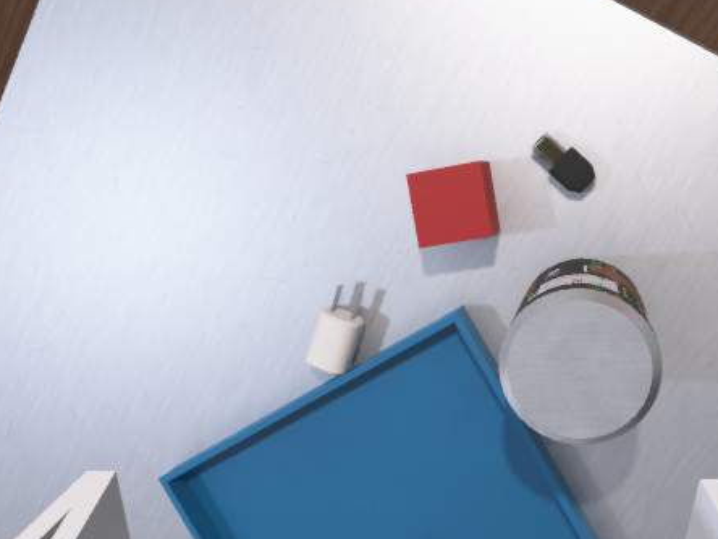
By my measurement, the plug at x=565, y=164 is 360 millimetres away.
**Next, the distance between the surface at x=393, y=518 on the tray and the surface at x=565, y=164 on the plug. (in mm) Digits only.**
200

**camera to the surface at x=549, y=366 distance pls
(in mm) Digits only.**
281

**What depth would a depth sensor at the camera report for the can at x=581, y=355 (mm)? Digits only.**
277

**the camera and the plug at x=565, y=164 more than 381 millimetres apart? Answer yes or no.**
no

